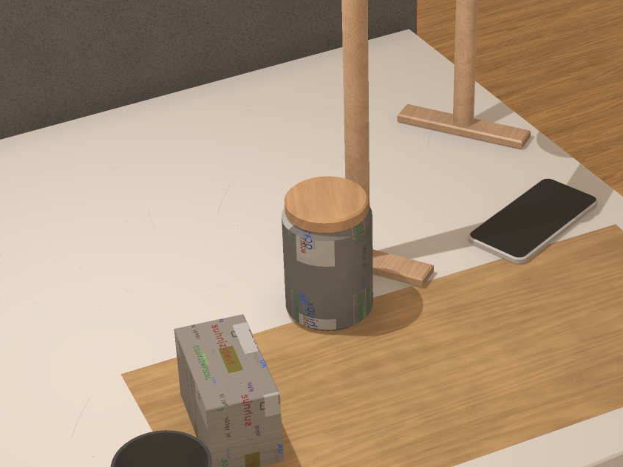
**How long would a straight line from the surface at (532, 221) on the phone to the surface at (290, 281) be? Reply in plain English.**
My estimate is 0.31 meters.

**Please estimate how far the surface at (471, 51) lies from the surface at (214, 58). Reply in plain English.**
Looks like 0.35 meters.

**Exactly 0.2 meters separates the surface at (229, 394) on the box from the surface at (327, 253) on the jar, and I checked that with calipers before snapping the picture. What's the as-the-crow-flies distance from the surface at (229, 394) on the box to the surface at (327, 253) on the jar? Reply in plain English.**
That's given as 0.2 meters.

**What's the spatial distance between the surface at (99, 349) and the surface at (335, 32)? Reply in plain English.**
I get 0.66 meters.

